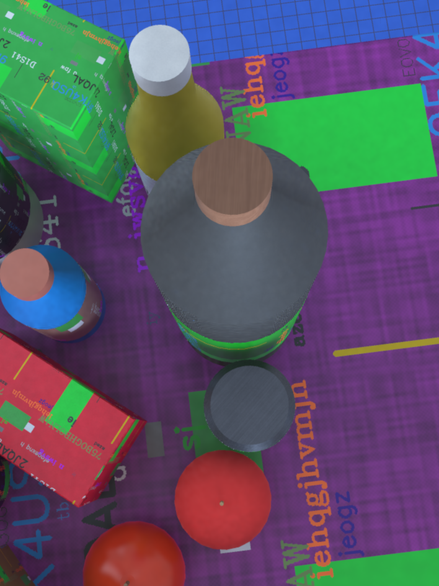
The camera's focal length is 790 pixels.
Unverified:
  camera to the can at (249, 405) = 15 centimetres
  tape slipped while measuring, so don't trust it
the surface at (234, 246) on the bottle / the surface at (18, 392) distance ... 25.6 centimetres
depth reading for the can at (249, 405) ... 45.5 centimetres
